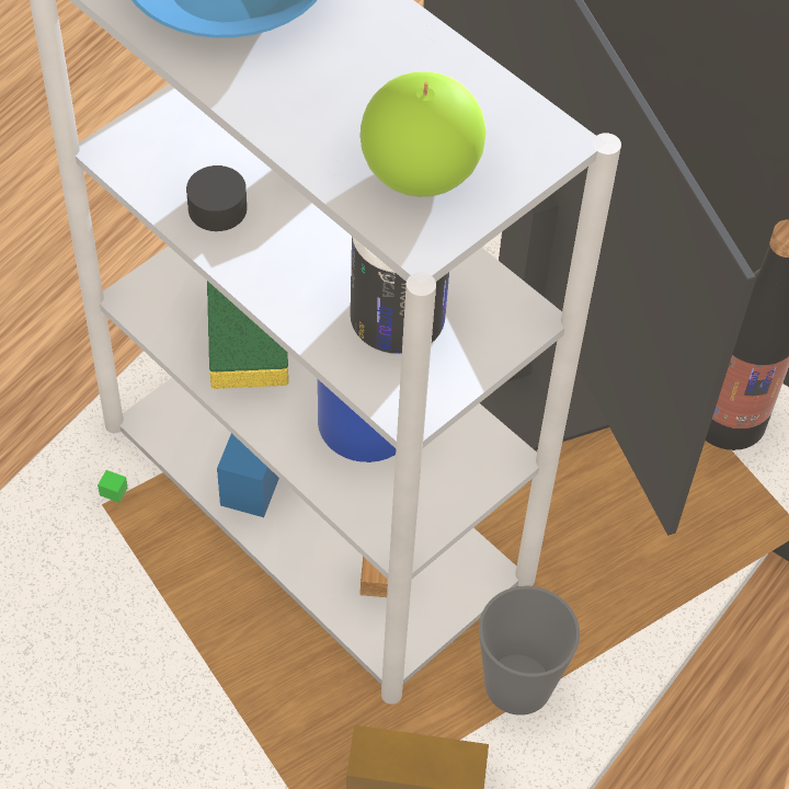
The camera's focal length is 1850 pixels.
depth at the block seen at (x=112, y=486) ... 1.83 m
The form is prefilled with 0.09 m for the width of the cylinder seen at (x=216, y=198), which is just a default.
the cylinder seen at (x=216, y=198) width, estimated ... 0.05 m
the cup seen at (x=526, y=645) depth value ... 1.73 m
